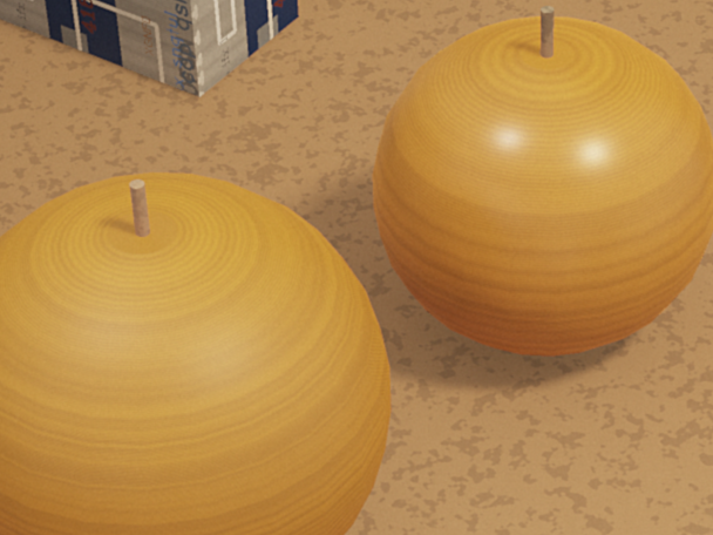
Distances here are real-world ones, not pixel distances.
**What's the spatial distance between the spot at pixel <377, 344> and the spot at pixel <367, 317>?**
0.5 centimetres.

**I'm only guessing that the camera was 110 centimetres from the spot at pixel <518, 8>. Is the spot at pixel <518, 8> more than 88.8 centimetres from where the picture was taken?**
No.

